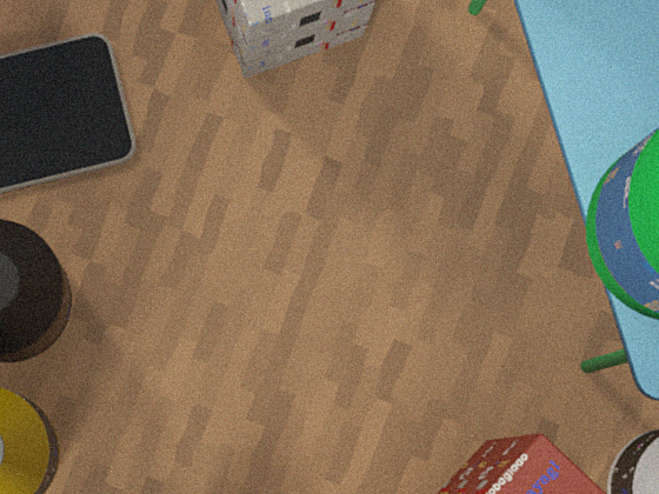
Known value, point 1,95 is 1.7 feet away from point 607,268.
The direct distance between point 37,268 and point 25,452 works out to 0.4 feet.
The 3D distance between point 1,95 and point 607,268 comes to 1.7 feet.
